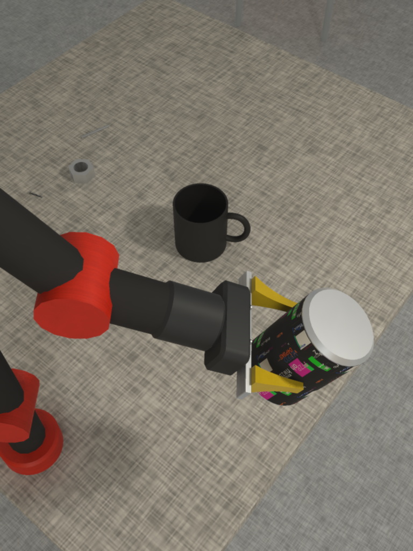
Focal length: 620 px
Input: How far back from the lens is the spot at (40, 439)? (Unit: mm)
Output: Approximately 750 mm
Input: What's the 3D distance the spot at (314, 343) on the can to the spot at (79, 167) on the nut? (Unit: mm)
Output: Approximately 696 mm
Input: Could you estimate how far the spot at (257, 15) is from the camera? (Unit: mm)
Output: Approximately 2747 mm
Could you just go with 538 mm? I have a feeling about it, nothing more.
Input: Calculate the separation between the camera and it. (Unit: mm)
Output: Approximately 2747 mm
